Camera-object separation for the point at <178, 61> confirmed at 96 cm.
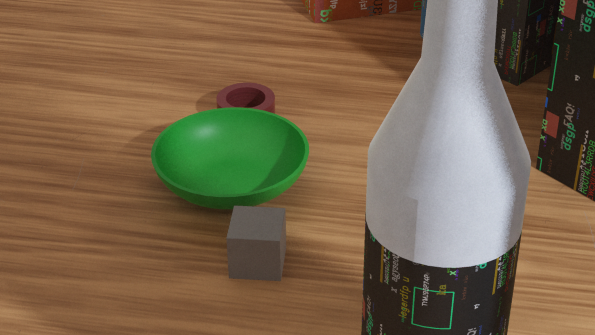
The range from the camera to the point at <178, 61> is 96 cm.
